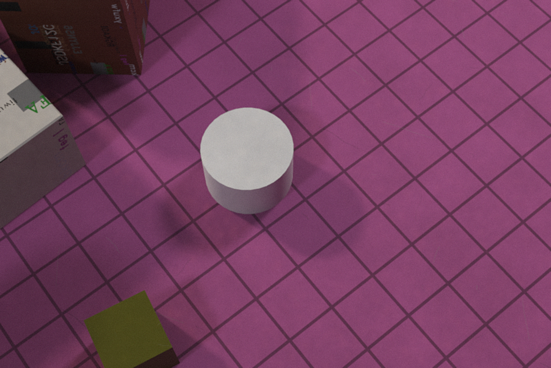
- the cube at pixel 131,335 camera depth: 14.2 in
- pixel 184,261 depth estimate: 16.1 in
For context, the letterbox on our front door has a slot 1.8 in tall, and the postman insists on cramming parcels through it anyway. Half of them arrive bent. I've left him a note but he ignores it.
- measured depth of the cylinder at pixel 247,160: 15.7 in
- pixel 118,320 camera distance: 14.3 in
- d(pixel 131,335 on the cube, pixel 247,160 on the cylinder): 4 in
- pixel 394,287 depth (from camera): 15.8 in
